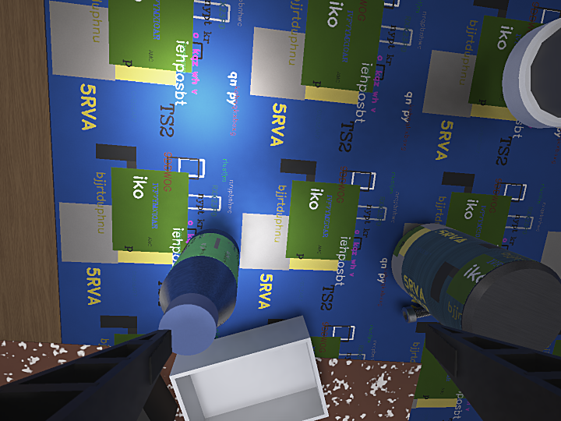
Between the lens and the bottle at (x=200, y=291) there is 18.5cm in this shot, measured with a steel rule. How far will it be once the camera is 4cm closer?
That comes to 14.5cm.

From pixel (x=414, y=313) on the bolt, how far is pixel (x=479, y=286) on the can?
It comes to 12.1cm.

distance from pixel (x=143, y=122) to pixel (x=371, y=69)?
I get 20.2cm.

